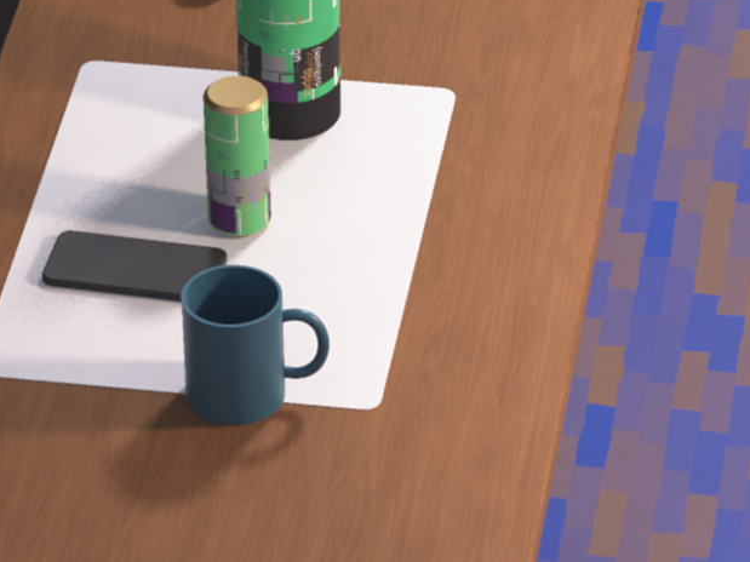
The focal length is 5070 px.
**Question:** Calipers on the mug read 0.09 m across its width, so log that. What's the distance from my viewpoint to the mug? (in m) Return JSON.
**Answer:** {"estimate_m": 3.06}

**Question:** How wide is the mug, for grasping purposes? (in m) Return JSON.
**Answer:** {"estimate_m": 0.09}

